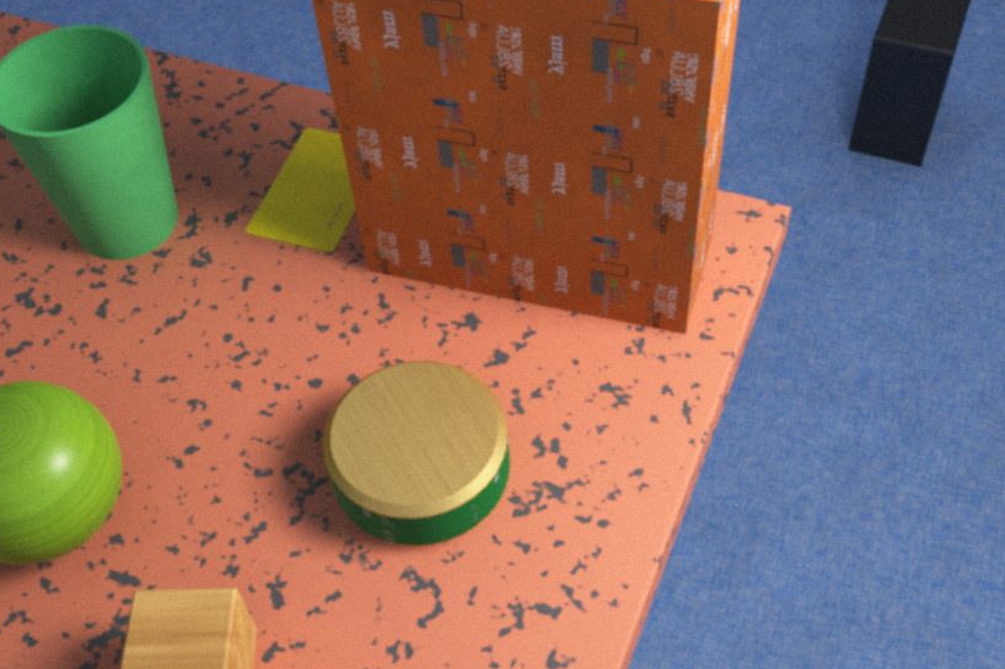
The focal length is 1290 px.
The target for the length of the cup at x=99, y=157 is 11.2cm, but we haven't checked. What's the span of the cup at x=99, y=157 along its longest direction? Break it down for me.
Depth ≈ 68.6 cm
Edge pixels: (36, 36), (171, 232)
Apparent span = √((171 - 36)² + (232 - 36)²) = 238 px
Actual span = depth · apparent span / focal length = 68.6 · 238 / 1290 = 12.7 cm
